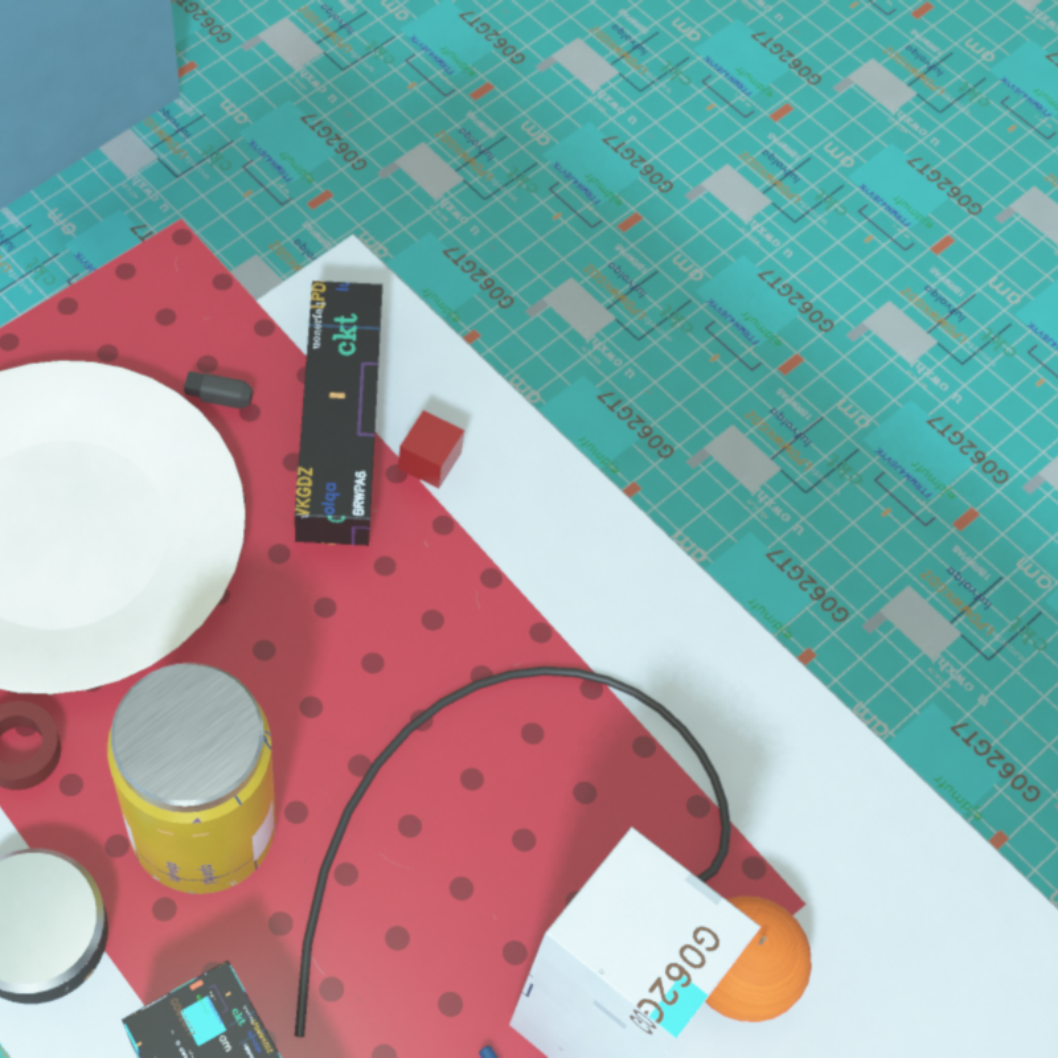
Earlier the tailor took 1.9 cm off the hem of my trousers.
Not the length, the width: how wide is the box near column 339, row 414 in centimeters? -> 4.8
